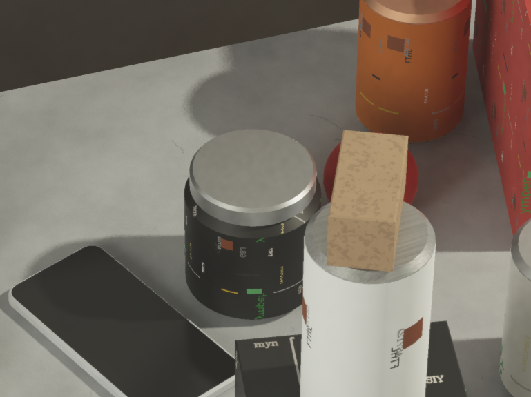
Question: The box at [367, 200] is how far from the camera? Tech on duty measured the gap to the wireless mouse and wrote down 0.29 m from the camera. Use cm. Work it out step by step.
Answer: Real span ≈ 3.5 cm
Opposite edges: (332, 195), (402, 205)
Span in the image = sqrt((402 - 332)^2 + (205 - 195)^2) = 71 px
Focal length ≈ 2780 px
Depth = focal length * real span / span in the image = 2780 * 3.5 / 71 = 137.0 cm
